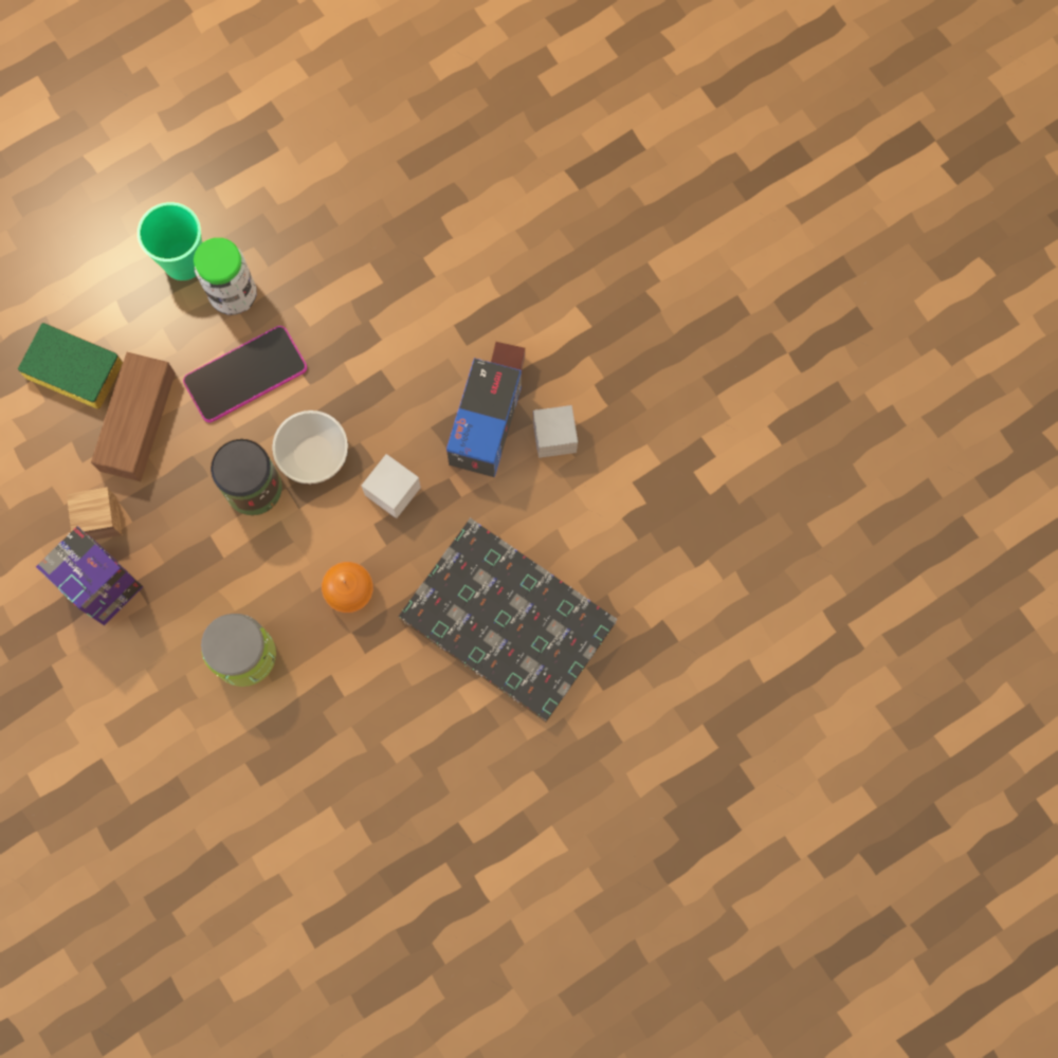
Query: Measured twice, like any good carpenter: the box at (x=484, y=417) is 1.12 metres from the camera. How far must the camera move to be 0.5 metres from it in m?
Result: 0.62
